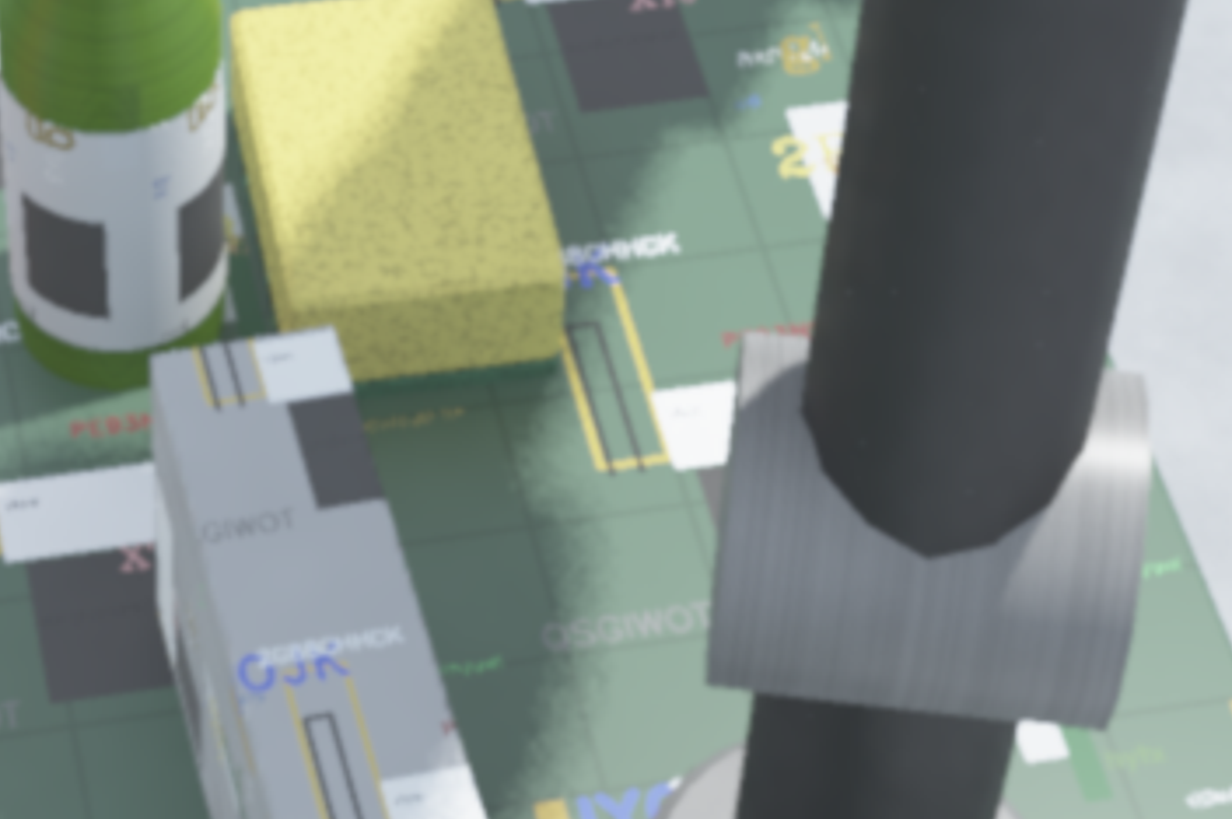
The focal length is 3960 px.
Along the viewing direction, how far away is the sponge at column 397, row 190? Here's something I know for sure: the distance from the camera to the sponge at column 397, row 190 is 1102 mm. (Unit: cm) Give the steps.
Distance = 110.2 cm (as stated)
Answer: 110.2 cm
